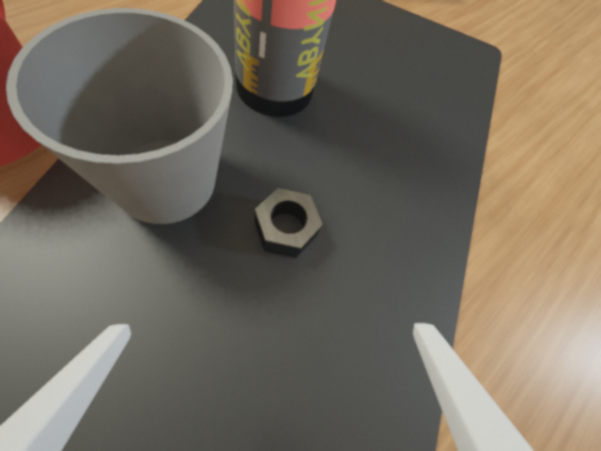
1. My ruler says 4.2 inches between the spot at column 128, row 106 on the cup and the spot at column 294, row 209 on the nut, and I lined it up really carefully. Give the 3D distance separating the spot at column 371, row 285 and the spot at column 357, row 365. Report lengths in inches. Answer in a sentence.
Taking depth into account, the spot at column 371, row 285 and the spot at column 357, row 365 are 1.8 inches apart.
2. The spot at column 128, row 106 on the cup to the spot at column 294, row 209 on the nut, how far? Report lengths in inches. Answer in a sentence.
The Euclidean distance from the spot at column 128, row 106 on the cup to the spot at column 294, row 209 on the nut measures 4.2 inches.
